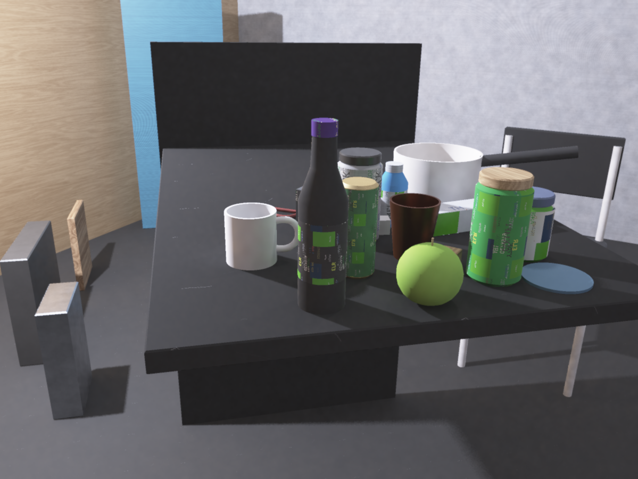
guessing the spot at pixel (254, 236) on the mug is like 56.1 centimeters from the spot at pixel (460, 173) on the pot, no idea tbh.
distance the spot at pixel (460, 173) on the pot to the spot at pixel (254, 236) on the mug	44.9 centimeters
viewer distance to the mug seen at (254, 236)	81.4 centimeters
